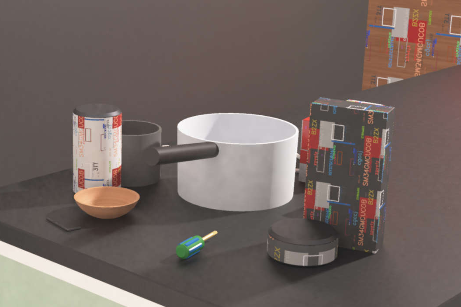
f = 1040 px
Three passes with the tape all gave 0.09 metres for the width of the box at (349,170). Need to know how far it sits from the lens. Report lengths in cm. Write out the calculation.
Real size ≈ 9.0 cm (from the question)
Opposite edges: (306, 171), (388, 179)
Size in pixels = √((388 - 306)² + (179 - 171)²) = 82 px
Depth = focal length · real size / size in pixels = 1040 · 9.0 / 82 = 114.1 cm
